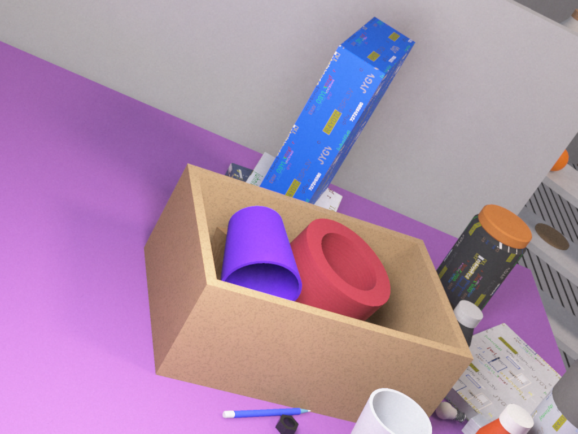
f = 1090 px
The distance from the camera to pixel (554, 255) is 243 centimetres.
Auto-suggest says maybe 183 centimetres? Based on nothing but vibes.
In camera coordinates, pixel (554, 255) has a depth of 243 centimetres.
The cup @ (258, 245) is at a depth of 105 centimetres.
